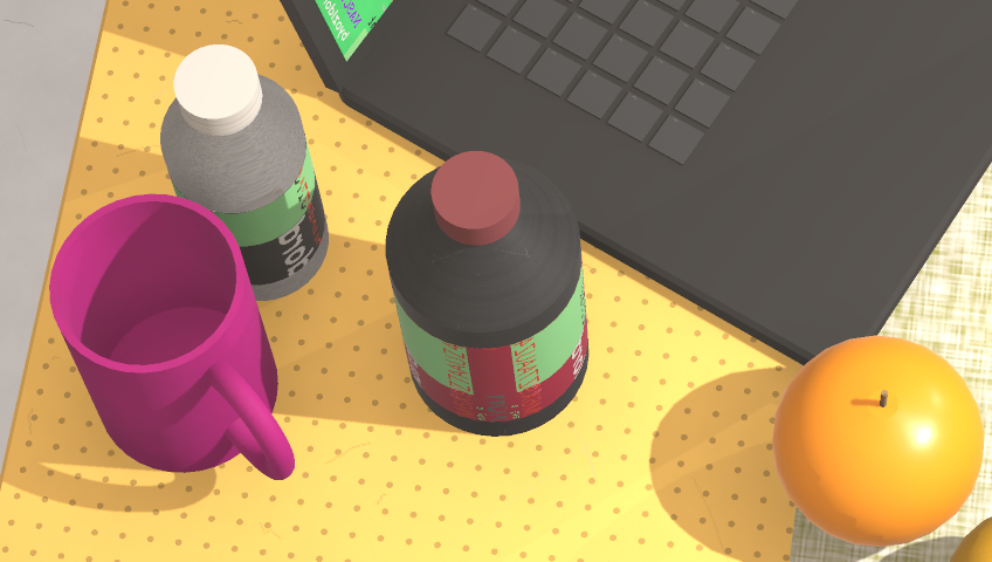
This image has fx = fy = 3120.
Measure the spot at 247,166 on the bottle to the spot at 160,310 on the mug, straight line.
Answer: 10.7 centimetres
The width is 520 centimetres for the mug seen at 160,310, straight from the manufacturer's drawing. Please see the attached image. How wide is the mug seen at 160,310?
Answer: 520 centimetres can't be right. It looks like about 6.8 centimetres.
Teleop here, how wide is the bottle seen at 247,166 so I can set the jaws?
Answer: 5.1 centimetres
